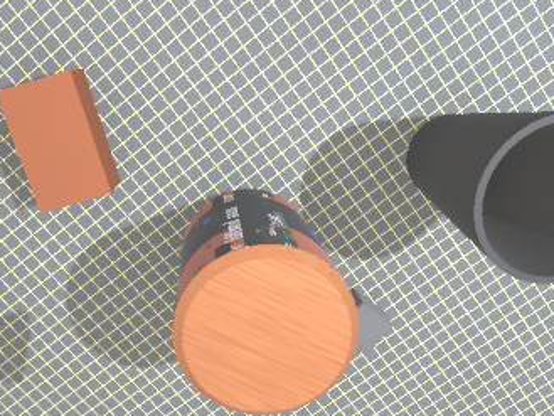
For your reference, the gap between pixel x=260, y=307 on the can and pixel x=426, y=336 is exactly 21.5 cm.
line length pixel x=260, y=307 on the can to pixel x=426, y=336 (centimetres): 21.5
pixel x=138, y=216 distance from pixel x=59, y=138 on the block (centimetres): 8.2
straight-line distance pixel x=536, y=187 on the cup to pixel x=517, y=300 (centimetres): 12.1
